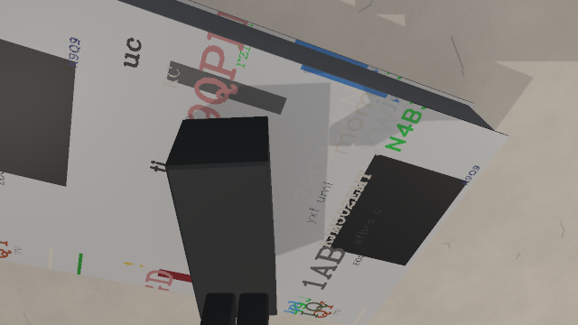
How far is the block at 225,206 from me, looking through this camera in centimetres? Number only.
11.9

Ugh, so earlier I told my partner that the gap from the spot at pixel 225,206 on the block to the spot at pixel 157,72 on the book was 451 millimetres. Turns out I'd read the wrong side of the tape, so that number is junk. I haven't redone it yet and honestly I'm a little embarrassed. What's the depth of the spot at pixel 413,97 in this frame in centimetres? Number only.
15.1

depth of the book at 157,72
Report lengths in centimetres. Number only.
12.7

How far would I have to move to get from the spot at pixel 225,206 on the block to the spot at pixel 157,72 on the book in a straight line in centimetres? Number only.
5

